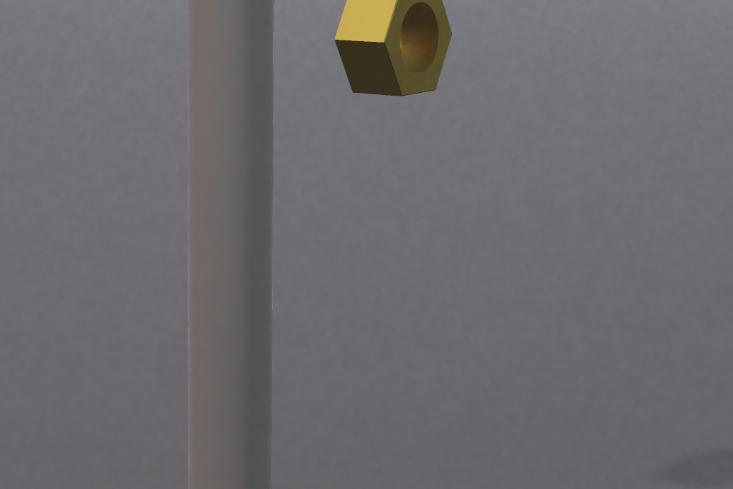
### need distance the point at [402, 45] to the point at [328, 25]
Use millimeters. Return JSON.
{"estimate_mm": 2849}

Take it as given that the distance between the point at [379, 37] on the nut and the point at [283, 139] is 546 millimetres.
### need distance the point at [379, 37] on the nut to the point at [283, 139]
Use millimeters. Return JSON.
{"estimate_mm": 546}

